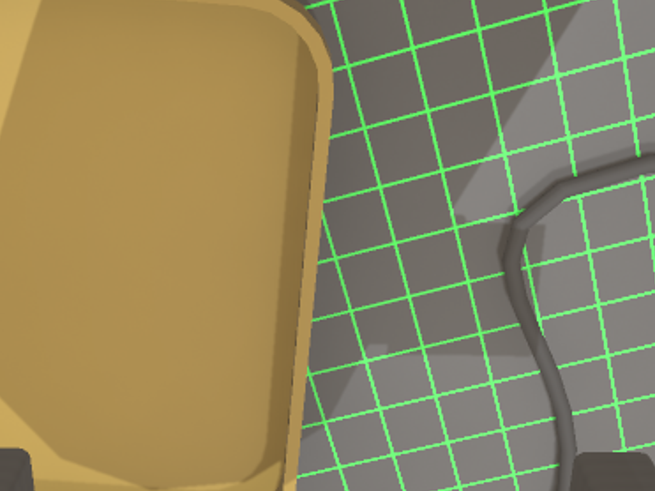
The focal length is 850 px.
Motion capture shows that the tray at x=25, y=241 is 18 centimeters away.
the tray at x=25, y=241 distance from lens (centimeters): 18
